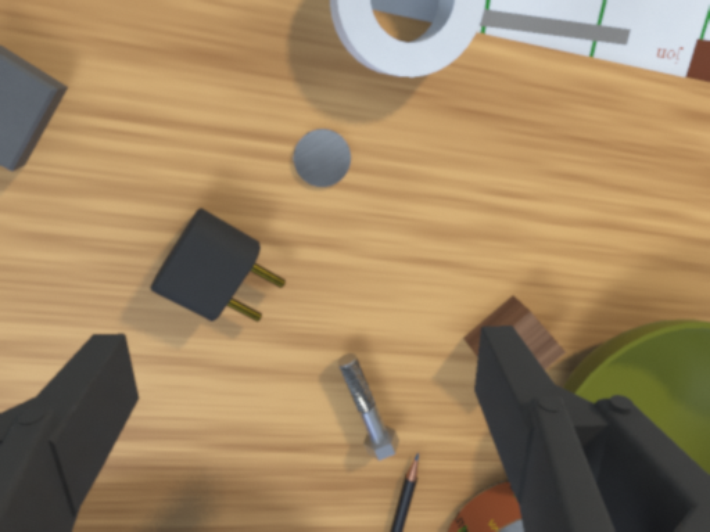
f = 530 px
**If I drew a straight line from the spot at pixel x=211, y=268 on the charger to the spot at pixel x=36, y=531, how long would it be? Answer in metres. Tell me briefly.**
That's roughly 0.123 m.

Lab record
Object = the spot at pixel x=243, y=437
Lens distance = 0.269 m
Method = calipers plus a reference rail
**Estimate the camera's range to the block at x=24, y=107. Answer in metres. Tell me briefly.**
Depth: 0.185 m.

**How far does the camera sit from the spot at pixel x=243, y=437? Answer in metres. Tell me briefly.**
It's 0.269 m, as stated.

